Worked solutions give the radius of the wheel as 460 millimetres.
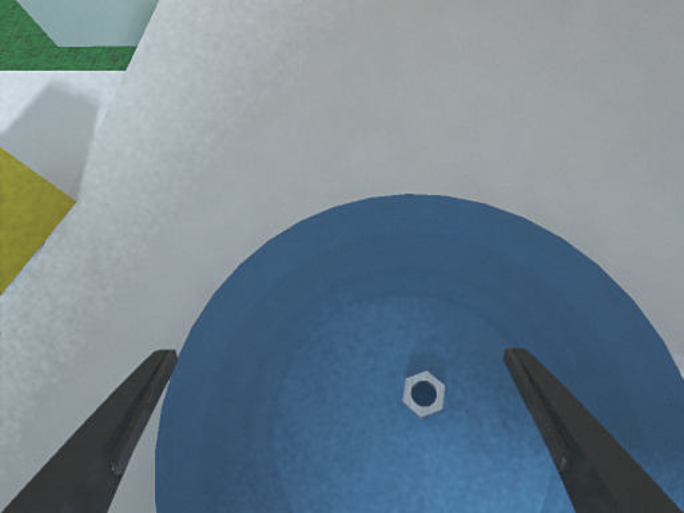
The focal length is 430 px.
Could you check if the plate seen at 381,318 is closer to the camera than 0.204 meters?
yes

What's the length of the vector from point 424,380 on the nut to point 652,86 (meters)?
The distance is about 0.162 meters.

